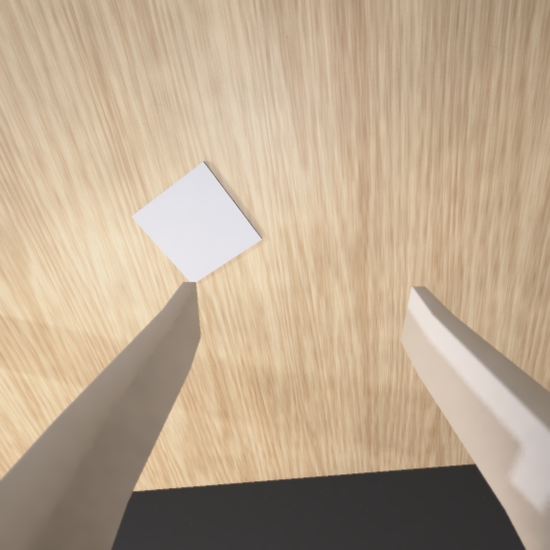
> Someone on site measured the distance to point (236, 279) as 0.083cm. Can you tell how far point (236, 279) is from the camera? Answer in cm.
Roughly 26.2cm. The 0.083cm figure must have the wrong number or unit.
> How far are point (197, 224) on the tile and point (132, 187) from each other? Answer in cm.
The distance is about 4.8cm.
